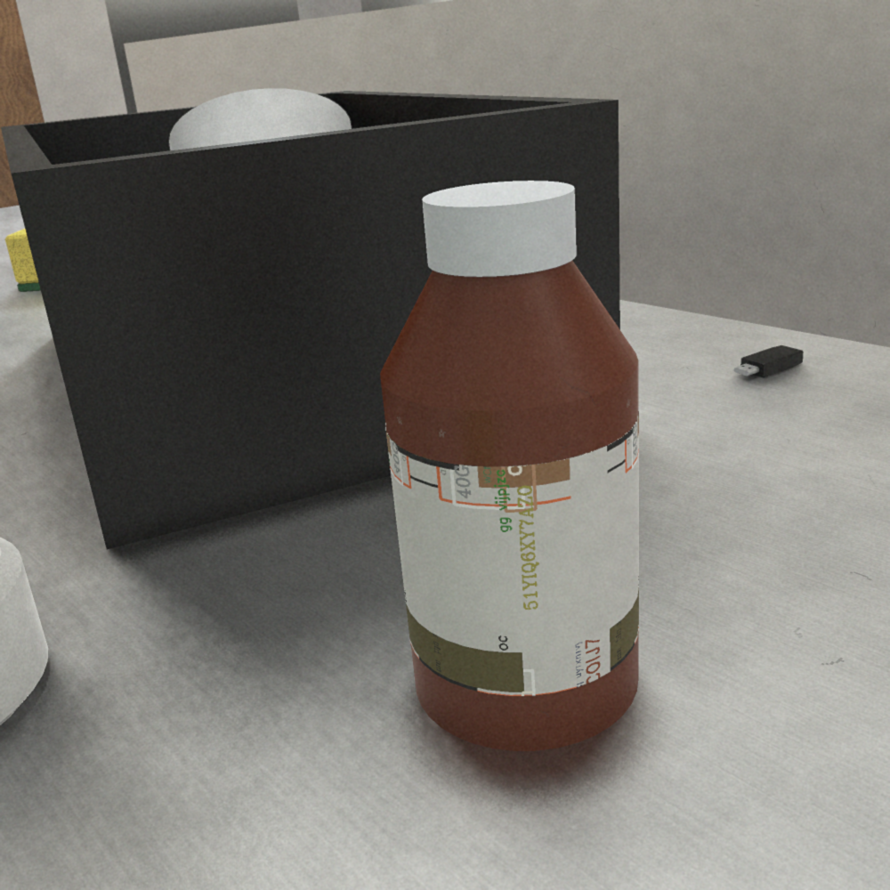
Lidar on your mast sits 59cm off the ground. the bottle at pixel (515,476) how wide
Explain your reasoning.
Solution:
Depth ≈ 19.7 cm
Edges: (390, 465), (638, 465)
Span in the image = 638 − 390 = 248 px
Focal length ≈ 940 px
Actual span = depth × span in the image / focal length = 19.7 × 248 / 940 = 5.2 cm
